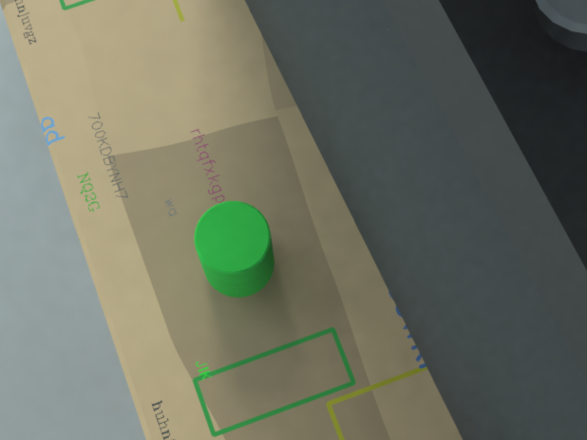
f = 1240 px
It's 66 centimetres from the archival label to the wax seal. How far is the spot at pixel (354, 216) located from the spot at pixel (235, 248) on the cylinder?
They're about 5.1 centimetres apart.
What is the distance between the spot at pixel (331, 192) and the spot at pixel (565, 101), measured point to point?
Around 8.8 centimetres.
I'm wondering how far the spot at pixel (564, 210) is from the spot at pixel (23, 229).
It comes to 84.6 centimetres.
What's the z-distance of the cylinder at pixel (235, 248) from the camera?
It's 39 centimetres away.
